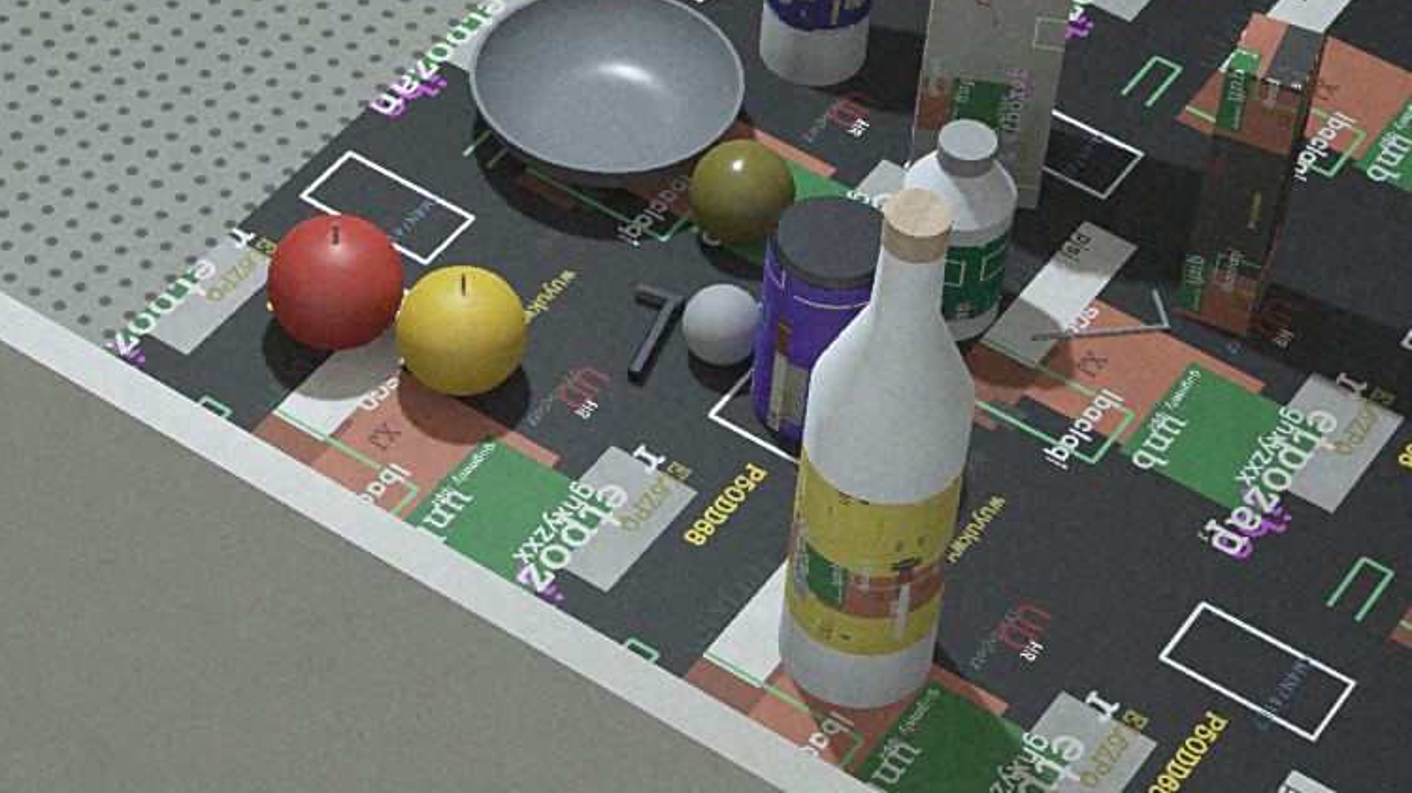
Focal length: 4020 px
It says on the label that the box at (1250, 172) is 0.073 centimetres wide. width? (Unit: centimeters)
About 4 centimetres, going by the photo. Is 0.073 centimetres a typo?
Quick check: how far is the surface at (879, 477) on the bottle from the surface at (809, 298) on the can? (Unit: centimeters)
18 centimetres
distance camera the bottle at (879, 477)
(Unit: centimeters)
183 centimetres
